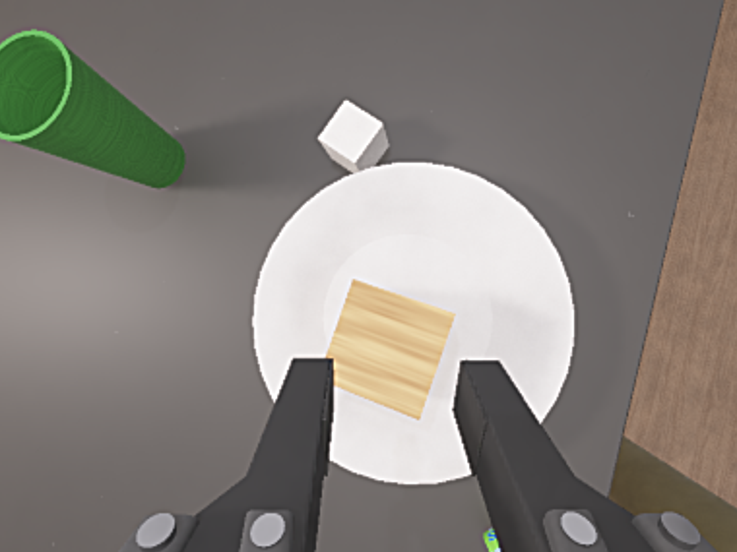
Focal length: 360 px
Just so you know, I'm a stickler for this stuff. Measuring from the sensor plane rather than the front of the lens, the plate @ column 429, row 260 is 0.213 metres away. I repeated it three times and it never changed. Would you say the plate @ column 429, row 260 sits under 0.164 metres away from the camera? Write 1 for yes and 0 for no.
0

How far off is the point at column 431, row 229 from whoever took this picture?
0.213 metres

